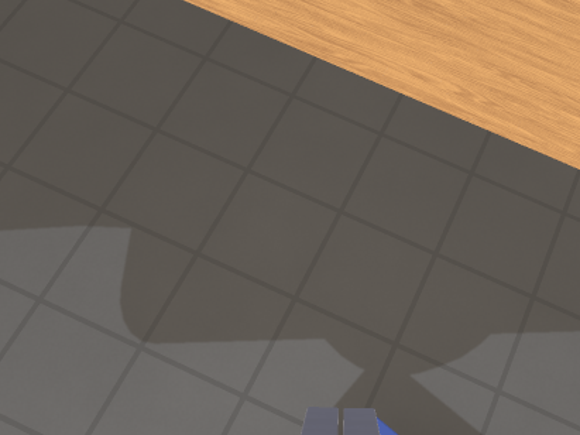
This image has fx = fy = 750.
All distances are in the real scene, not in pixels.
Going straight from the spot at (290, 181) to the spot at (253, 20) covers 111.2 centimetres.
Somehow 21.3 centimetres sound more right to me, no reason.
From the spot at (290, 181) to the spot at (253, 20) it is 111.2 centimetres.
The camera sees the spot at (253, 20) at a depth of 128.8 centimetres.
